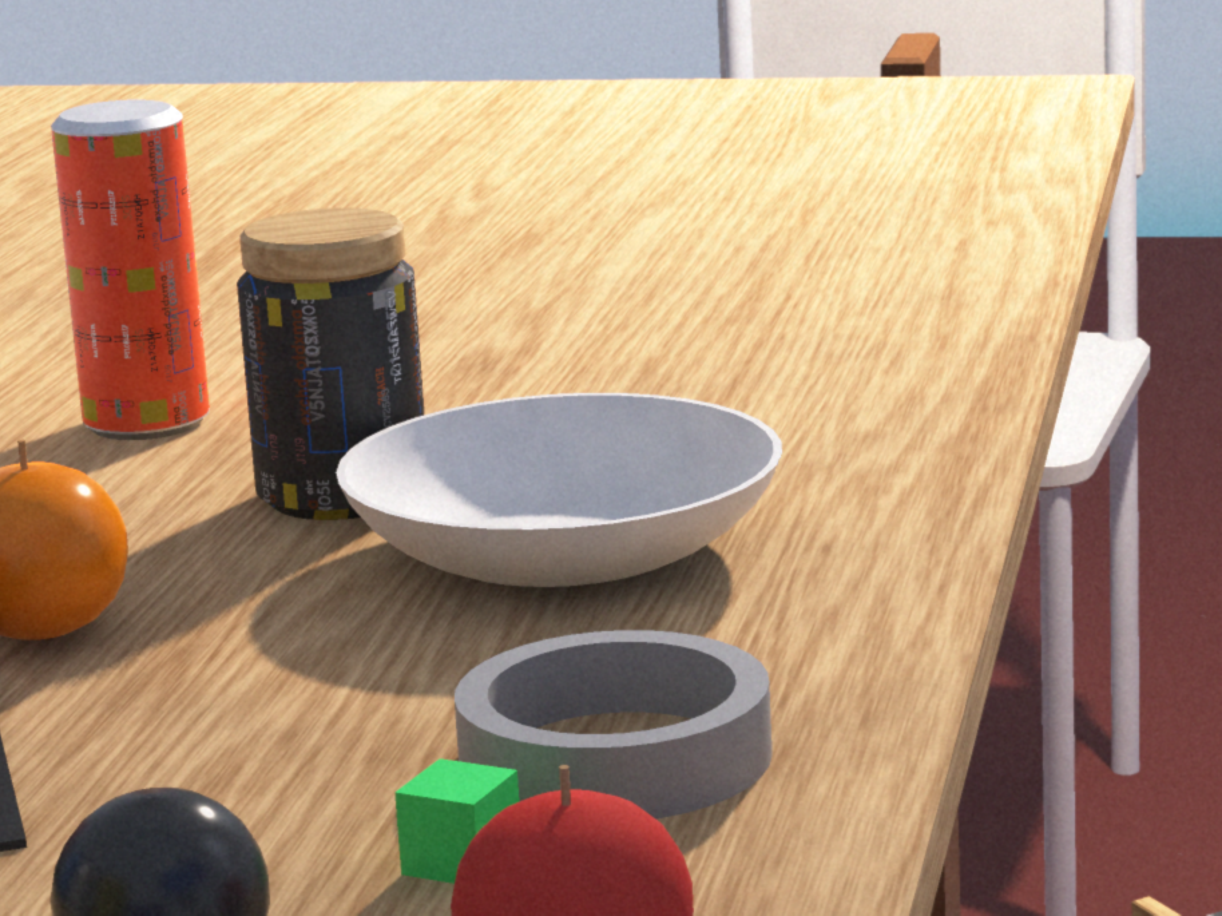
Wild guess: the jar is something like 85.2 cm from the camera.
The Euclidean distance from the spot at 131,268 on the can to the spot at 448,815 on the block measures 47.1 cm.
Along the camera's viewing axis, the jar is 120 cm out.
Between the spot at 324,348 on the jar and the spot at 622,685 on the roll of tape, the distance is 23.7 cm.
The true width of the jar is 6.5 cm.
